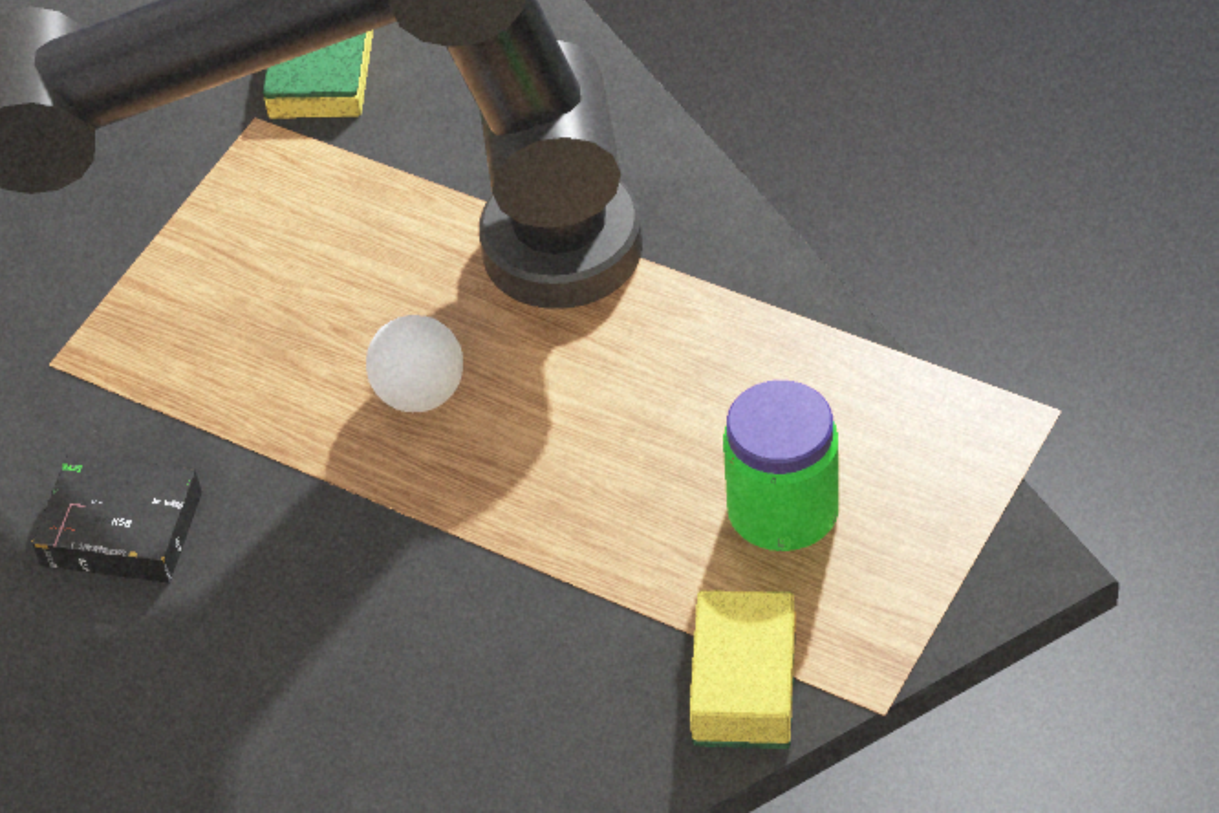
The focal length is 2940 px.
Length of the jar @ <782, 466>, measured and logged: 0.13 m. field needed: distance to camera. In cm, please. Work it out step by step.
Actual span ≈ 13.0 cm (your figure)
Edges: (778, 381), (784, 550)
Span in the image = √((784 − 778)² + (550 − 381)²) = 169 px
Distance = focal length × actual span ÷ span in the image = 2940 × 13.0 ÷ 169 = 226.2 cm
